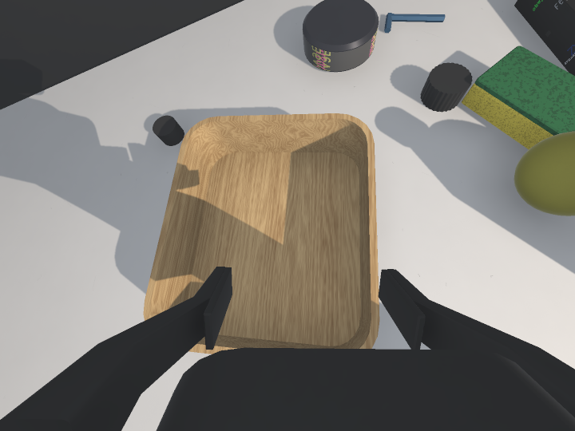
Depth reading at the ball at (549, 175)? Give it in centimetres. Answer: 19.7 cm
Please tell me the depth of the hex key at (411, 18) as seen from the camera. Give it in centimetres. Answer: 32.2 cm
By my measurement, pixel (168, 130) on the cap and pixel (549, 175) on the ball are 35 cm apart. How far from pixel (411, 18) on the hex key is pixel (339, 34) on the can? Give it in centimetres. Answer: 11 cm
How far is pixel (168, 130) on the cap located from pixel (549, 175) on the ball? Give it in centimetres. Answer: 35 cm
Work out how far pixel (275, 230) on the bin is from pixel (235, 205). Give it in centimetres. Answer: 5.1 cm
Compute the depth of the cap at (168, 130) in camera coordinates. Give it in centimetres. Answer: 29.7 cm
